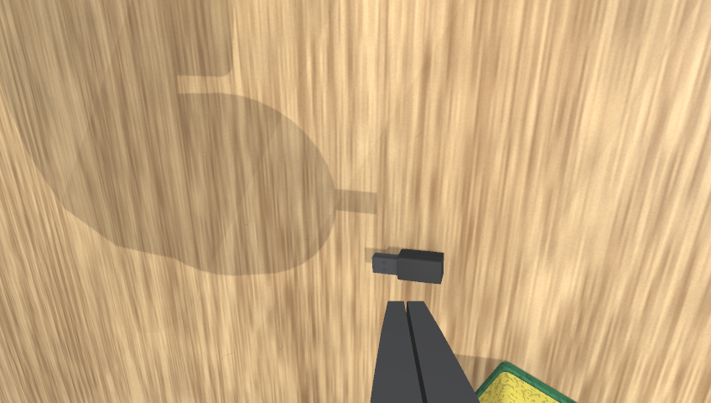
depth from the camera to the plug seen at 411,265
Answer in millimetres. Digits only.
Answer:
181
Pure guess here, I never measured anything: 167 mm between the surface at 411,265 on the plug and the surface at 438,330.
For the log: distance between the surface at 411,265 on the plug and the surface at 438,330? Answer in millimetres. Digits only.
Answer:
97
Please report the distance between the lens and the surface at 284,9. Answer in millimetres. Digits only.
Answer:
172
